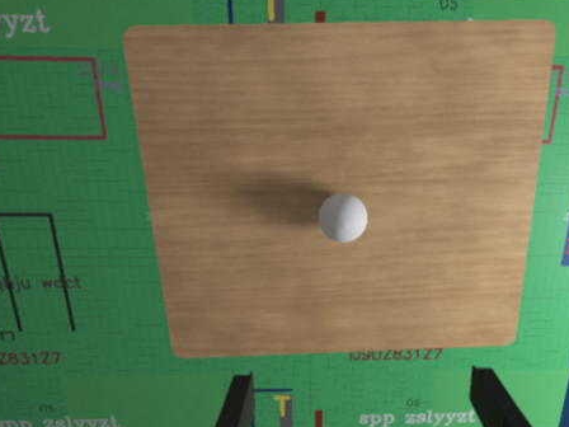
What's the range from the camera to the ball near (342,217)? around 30.6 cm
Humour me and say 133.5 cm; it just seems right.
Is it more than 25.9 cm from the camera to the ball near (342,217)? yes
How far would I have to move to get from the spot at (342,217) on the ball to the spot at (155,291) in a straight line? around 18.8 cm
